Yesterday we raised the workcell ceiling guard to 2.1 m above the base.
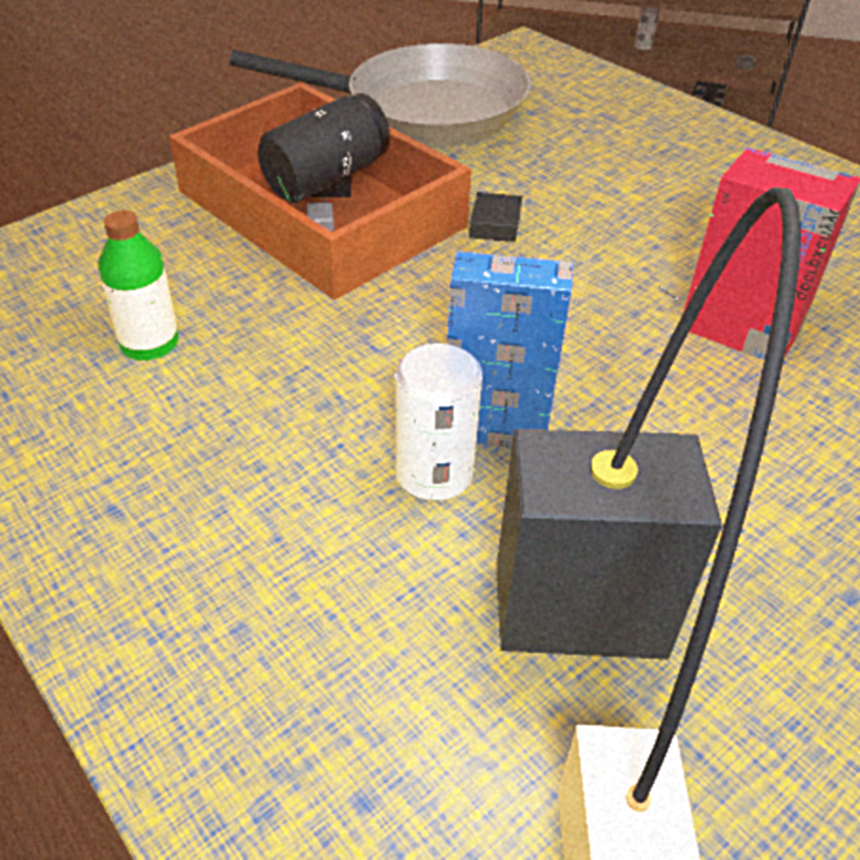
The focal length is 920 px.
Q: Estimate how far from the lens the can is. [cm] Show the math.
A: True span ~ 6.3 cm
Edge pixels: (395, 419), (476, 425)
Apparent span = sqrt((476 - 395)**2 + (425 - 419)**2) = 81 px
Distance = focal length * true span / apparent span = 920 * 6.3 / 81 = 71.6 cm
